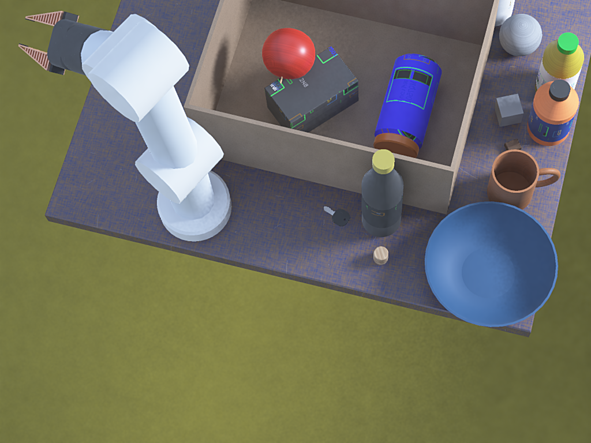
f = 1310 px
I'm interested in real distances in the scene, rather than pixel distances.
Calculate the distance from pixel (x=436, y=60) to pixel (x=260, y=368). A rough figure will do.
0.9 metres.
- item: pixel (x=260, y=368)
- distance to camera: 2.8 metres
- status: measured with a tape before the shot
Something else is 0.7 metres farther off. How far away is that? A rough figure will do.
3.5 metres.
